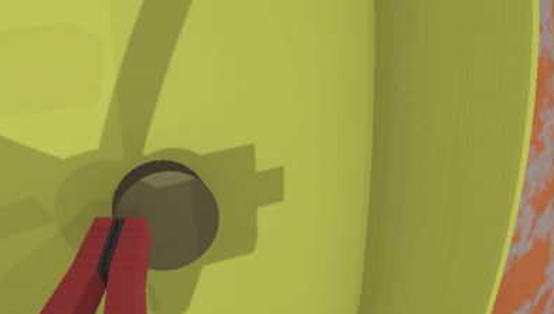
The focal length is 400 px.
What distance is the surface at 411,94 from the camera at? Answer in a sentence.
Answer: It's 16.7 centimetres away.
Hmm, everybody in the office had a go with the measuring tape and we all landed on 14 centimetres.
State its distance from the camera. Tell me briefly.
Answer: 14 centimetres, going by the figure you gave.
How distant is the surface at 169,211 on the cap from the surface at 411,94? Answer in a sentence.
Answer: It comes to 9.4 centimetres.
